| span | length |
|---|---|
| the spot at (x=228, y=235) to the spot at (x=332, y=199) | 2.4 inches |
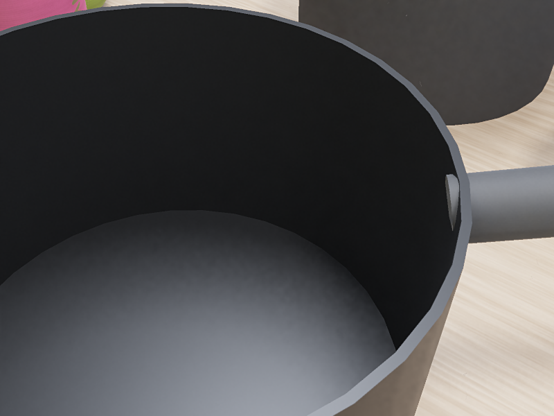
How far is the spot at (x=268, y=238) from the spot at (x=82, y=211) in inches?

3.6 inches

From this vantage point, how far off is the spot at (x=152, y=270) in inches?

13.5 inches

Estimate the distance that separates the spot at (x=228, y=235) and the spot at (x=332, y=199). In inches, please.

2.4 inches

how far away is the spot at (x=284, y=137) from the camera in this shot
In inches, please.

12.8 inches

